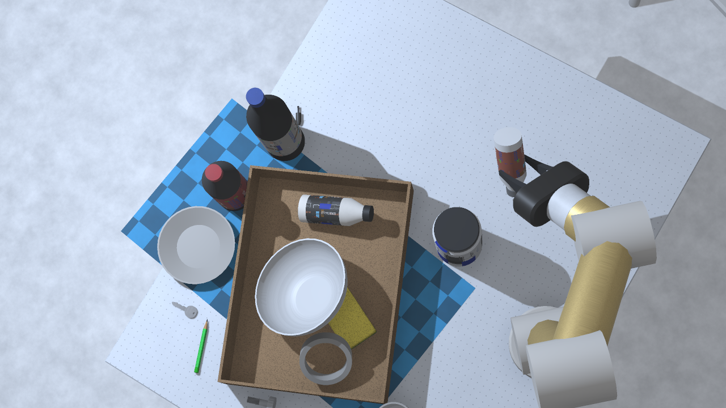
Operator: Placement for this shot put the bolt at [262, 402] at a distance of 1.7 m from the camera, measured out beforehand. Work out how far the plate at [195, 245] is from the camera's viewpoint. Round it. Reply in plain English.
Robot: 1.8 m from the camera.
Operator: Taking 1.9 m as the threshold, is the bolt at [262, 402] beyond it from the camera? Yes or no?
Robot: no
